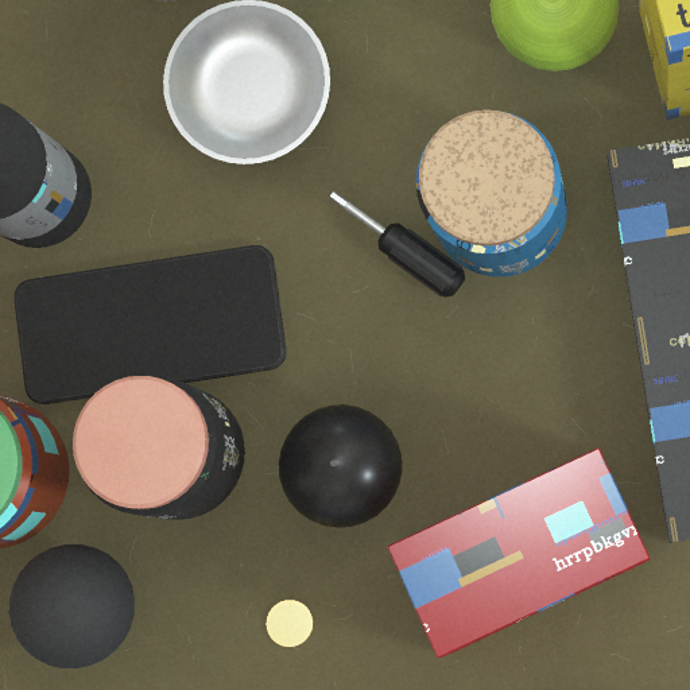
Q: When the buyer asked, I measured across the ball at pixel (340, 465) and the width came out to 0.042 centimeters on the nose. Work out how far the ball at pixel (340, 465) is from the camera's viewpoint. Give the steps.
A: 0.042 centimeters can't be right, so I'll go by the picture.
Physical span ≈ 6.5 cm
Endpoints: (297, 423), (383, 509)
Span in the image = sqrt((383 - 297)^2 + (509 - 423)^2) = 122 px
Focal length ≈ 2730 px
Distance from the camera = focal length * physical span / span in the image = 2730 * 6.5 / 122 = 145.5 cm
